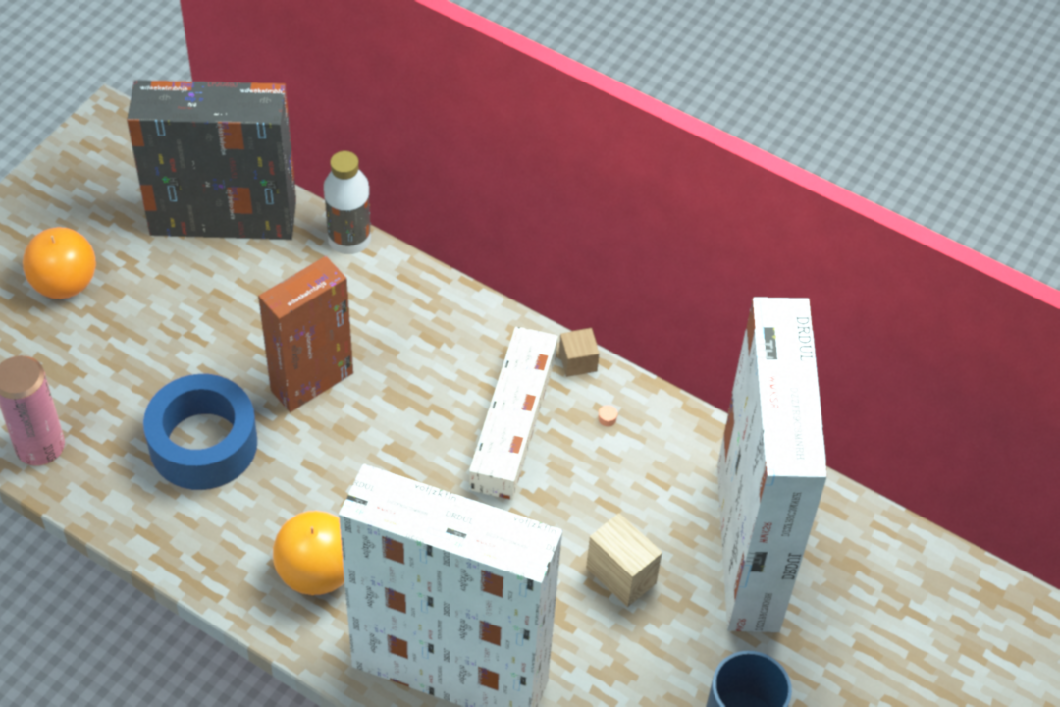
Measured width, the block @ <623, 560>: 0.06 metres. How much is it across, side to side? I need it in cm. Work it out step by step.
Physical span ≈ 6.0 cm (given)
So the width is 6.0 cm.
